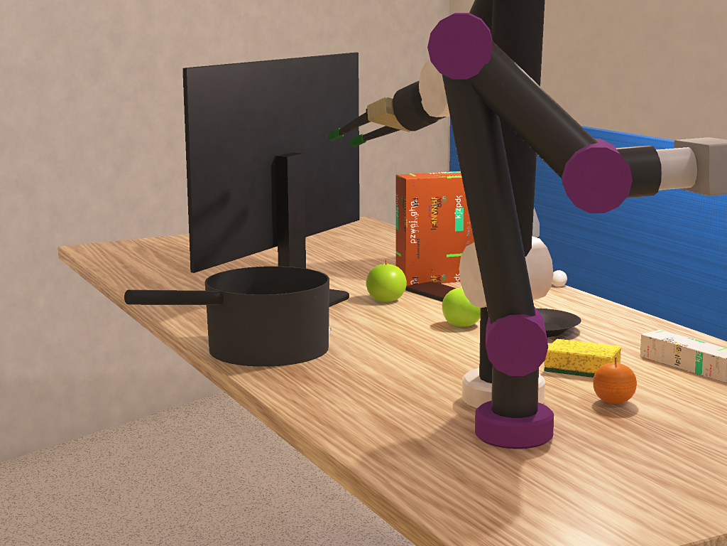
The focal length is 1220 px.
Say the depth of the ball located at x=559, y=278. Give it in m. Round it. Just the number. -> 2.4
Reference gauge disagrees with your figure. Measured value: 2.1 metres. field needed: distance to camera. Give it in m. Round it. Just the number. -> 2.1
